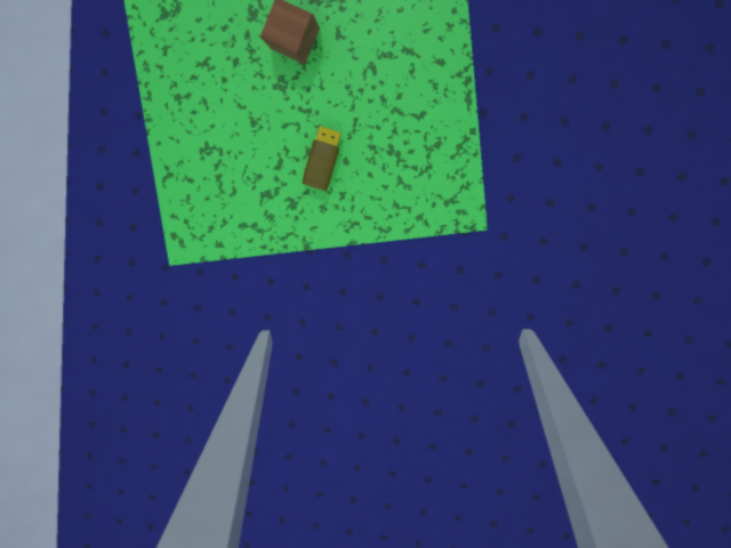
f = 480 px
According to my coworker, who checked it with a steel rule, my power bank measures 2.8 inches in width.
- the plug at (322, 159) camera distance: 12 inches
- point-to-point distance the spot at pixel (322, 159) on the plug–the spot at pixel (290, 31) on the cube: 2.9 inches
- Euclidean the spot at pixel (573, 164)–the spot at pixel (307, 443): 10.1 inches
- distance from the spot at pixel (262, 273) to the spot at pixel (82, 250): 5.1 inches
